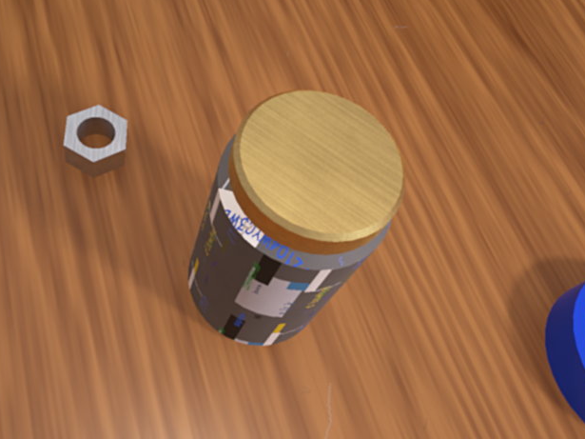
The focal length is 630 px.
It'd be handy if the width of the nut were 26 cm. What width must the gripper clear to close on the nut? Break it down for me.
Distance from the camera: about 33.2 cm
Edges: (65, 139), (125, 143)
Span in pixels = sqrt((125 - 65)^2 + (143 - 139)^2) = 60 px
True span = distance from the camera * span in pixels / focal length = 33.2 * 60 / 630 = 3.2 cm
